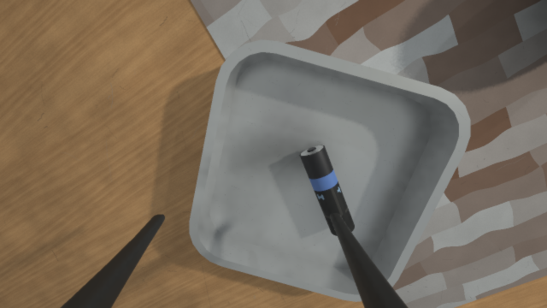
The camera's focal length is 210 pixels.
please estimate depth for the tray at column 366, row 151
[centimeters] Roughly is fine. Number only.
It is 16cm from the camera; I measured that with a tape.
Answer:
16
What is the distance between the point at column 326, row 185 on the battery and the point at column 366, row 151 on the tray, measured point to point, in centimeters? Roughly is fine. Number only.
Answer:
4
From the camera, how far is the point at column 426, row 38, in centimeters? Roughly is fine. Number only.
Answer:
14
